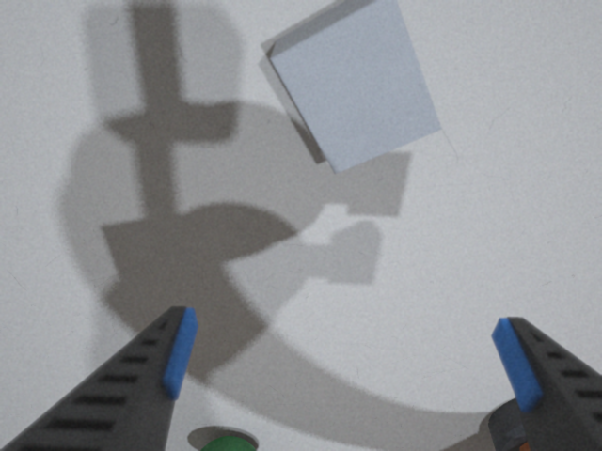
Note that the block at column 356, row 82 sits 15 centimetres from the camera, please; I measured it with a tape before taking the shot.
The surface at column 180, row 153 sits 20.2 centimetres from the camera.
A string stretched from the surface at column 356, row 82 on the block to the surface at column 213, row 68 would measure 6.4 centimetres.
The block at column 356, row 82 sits 15 centimetres from the camera.
